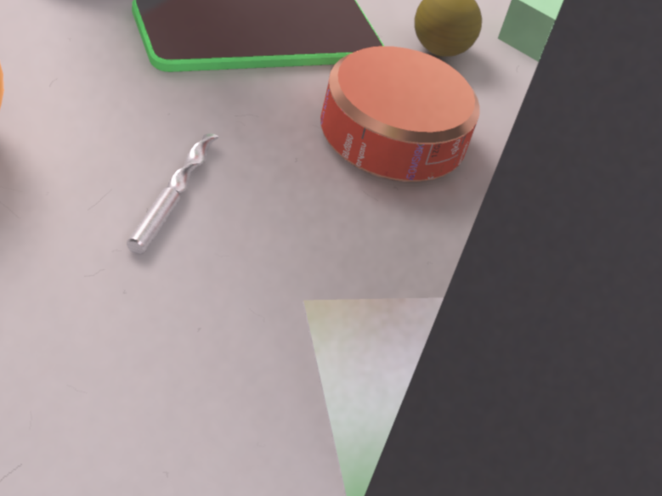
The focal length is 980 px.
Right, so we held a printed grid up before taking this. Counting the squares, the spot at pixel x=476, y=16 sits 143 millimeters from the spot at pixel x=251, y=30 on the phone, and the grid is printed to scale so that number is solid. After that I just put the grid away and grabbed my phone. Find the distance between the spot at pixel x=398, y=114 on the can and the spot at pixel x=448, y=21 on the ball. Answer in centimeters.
11.5 centimetres

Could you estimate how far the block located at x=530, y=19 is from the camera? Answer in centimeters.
65.1 centimetres

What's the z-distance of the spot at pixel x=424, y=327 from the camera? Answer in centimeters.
47 centimetres

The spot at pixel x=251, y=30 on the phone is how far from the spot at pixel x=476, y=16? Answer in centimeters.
14.3 centimetres

